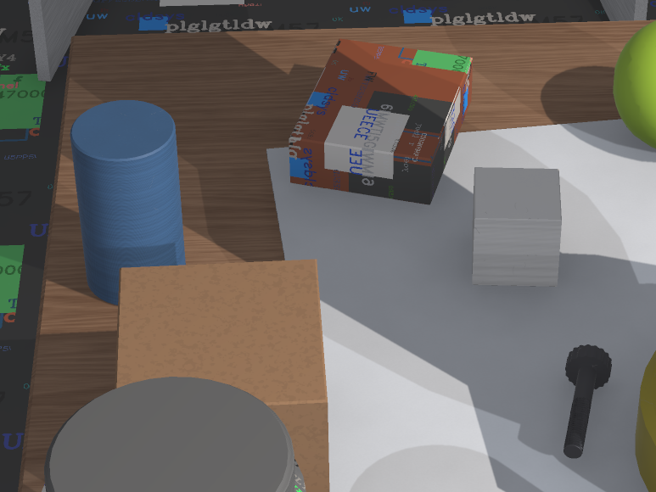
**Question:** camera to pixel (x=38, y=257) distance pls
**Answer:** The camera is 207.1 cm from pixel (x=38, y=257).

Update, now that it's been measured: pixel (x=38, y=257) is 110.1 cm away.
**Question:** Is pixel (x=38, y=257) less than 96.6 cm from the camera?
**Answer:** No.

